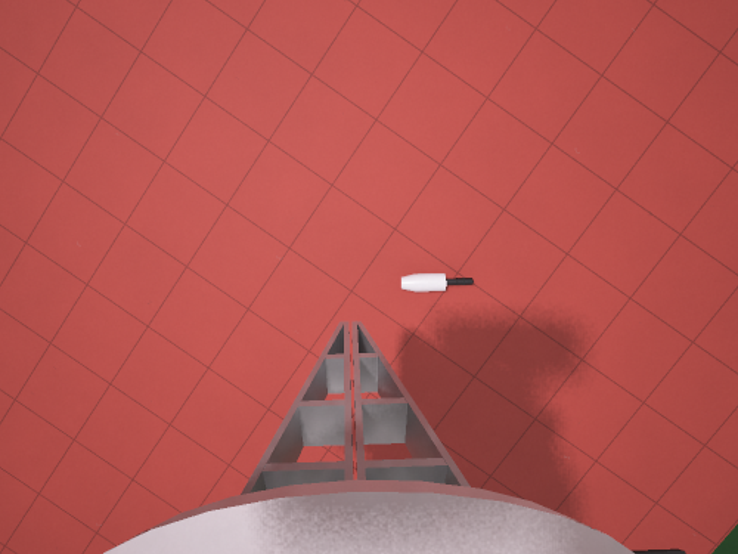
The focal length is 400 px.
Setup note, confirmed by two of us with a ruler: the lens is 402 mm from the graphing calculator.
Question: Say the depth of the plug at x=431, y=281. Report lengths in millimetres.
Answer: 198 mm

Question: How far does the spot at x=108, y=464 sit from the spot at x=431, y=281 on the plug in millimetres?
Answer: 202 mm

